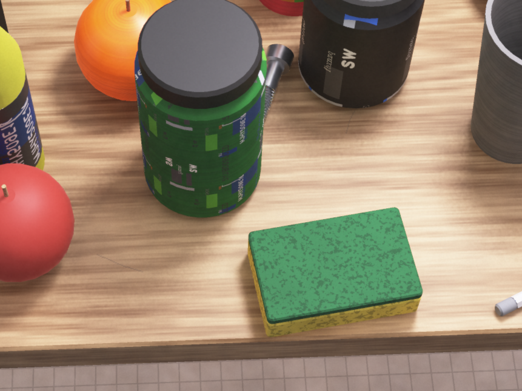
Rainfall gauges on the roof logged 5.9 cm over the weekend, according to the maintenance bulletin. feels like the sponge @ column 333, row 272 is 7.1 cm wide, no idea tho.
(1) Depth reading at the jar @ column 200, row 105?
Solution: approximately 68.6 cm
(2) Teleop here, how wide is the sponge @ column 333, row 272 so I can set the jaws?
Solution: approximately 6.3 cm
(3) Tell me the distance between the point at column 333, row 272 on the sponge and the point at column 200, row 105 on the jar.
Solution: approximately 13.4 cm
